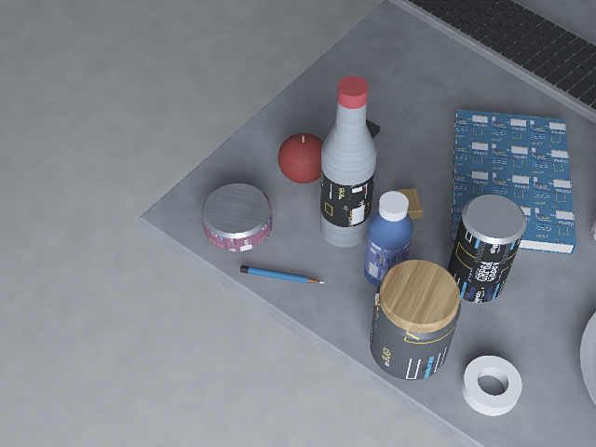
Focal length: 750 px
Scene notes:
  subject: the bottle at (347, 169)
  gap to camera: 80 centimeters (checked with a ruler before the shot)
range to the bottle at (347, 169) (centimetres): 80
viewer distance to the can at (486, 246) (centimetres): 77.2
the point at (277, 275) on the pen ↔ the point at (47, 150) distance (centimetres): 129.5
